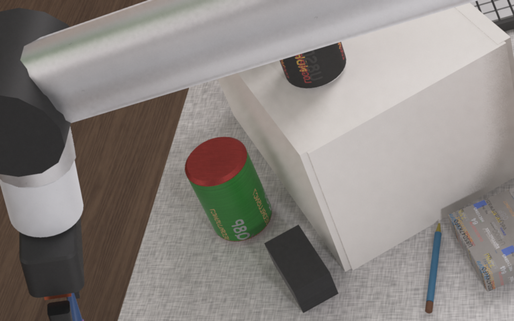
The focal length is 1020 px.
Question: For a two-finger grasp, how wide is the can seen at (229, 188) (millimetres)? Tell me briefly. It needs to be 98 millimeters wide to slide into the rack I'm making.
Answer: 72 millimeters

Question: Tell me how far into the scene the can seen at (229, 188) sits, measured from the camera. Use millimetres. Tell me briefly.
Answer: Approximately 1137 millimeters.

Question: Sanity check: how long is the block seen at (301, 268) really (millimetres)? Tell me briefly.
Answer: Estimated 90 millimeters.

